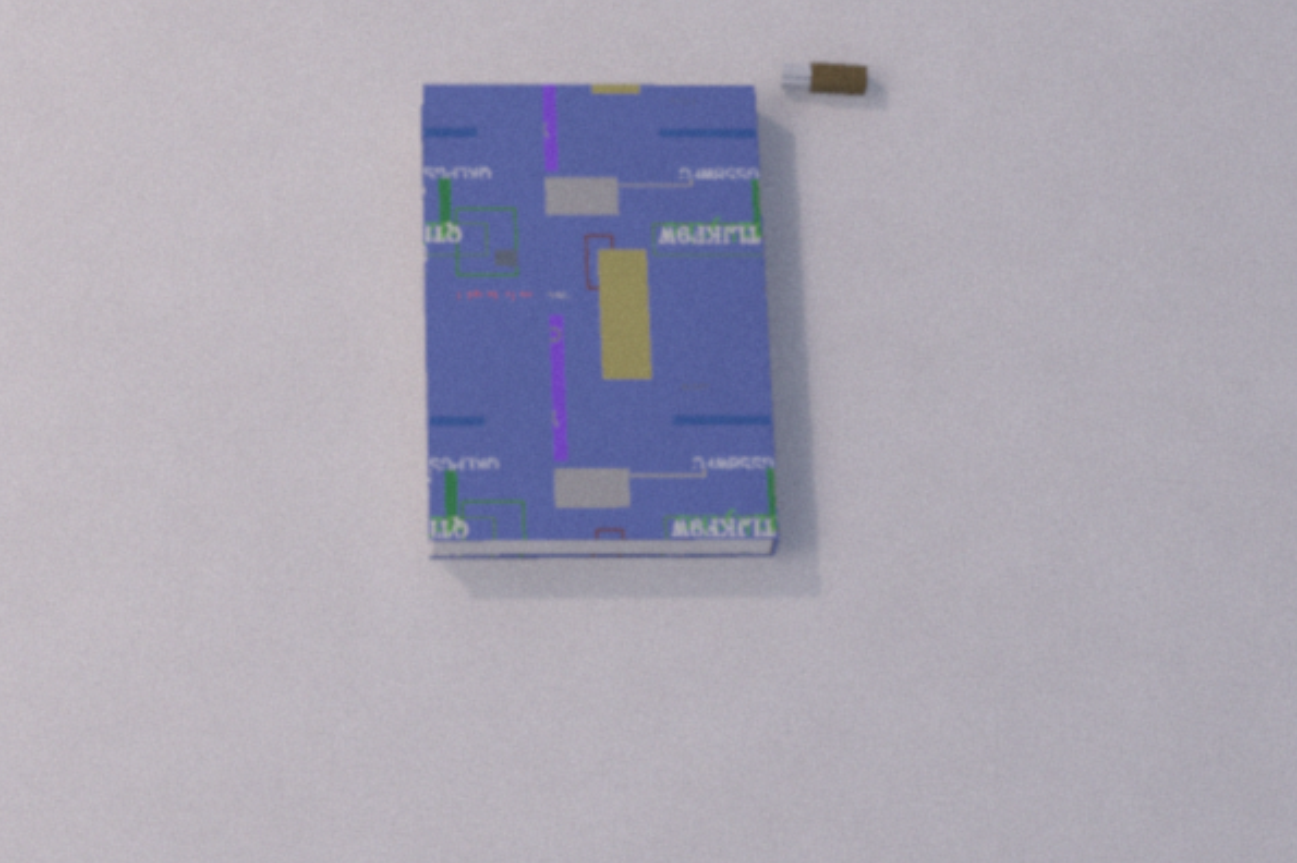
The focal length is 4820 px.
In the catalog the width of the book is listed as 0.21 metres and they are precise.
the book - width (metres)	0.21
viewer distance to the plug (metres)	3.08
